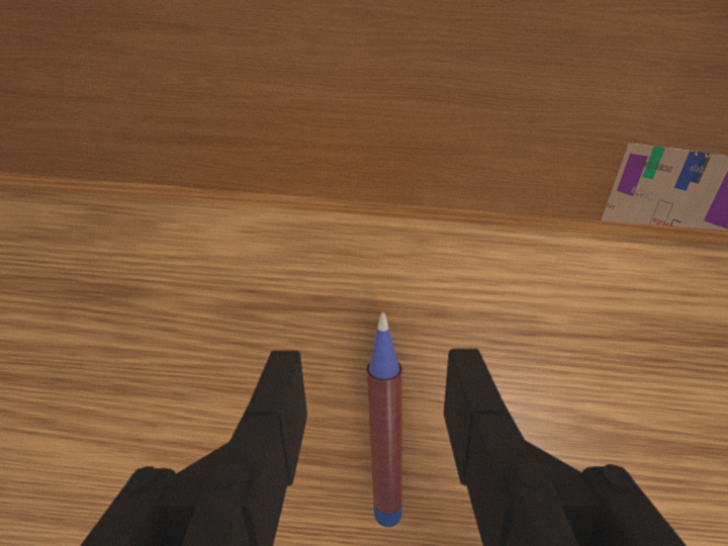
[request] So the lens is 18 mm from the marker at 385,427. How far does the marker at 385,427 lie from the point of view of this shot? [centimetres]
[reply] About 18.2 centimeters, going by the photo. Is 18 mm a typo?
